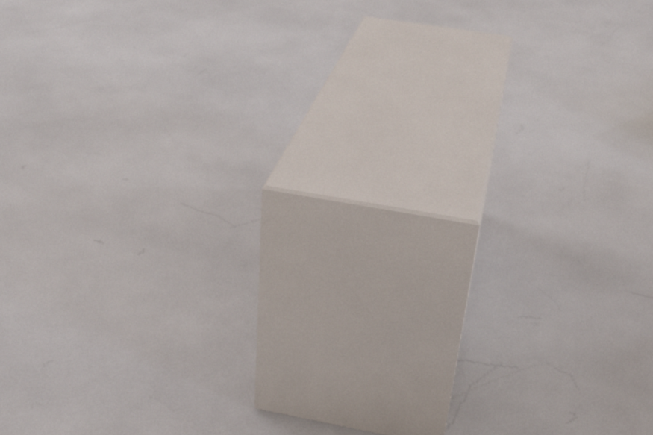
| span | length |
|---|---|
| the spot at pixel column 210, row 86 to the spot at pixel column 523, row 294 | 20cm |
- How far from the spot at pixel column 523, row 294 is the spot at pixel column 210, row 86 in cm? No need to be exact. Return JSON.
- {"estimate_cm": 20}
